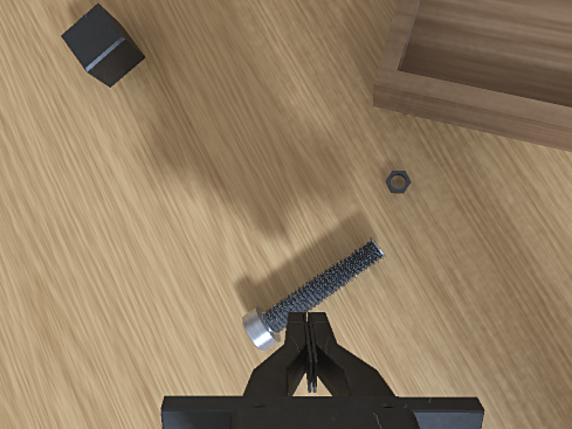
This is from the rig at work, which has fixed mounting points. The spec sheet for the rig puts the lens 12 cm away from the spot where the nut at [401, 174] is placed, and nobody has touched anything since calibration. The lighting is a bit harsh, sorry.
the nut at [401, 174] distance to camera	12 cm.
